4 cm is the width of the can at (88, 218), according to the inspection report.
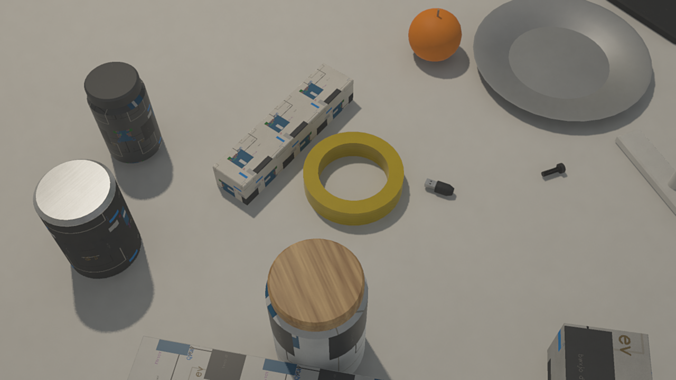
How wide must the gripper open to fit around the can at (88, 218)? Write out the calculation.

True size ≈ 4.0 cm (from the question)
No estimate is needed, so the answer is 4.0 cm.
